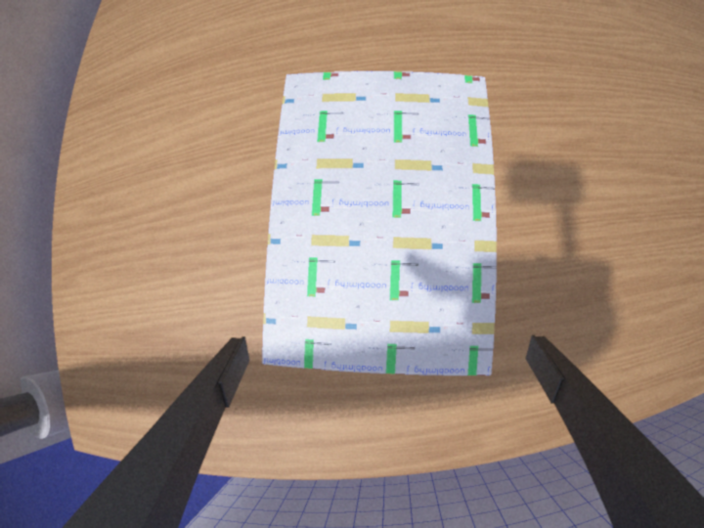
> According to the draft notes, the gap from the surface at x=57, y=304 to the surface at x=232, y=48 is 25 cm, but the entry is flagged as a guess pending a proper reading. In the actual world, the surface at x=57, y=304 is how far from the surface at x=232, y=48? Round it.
About 39 cm
